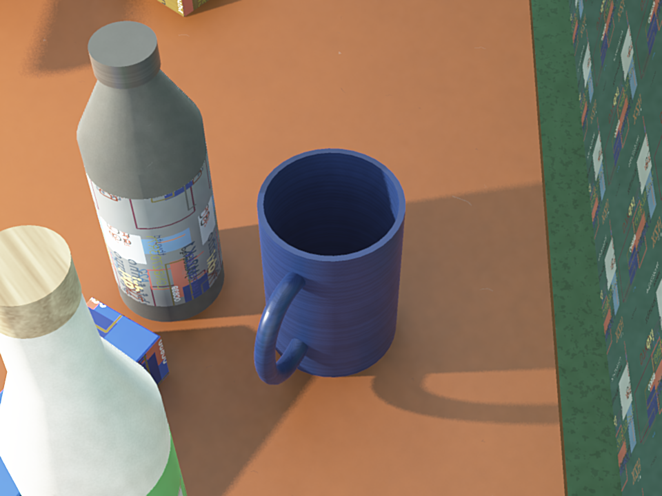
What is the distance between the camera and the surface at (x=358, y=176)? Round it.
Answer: Around 0.52 m.
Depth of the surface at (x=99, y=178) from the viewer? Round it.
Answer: Around 0.49 m.
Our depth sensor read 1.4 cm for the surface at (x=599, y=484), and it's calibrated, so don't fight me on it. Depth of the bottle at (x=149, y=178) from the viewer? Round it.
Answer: Around 0.48 m.
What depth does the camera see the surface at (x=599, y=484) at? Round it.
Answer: I think there's been a mix-up: it looks like 1.36 m, not 1.4 cm.
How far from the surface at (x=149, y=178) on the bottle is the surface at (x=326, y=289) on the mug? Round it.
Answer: Around 0.1 m.
